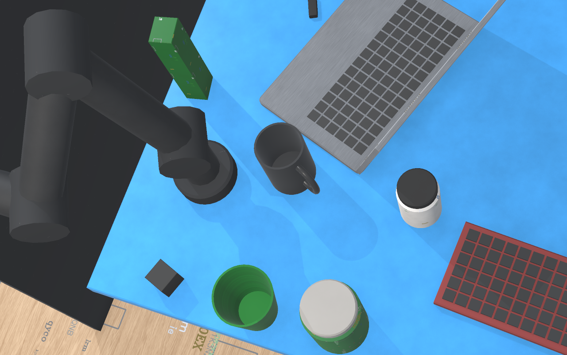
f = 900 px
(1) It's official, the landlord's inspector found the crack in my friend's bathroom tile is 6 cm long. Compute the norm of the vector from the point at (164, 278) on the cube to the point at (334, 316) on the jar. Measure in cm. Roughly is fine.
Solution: They're about 29 cm apart.
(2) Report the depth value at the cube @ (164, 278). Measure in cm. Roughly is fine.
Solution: Its depth is about 136 cm.
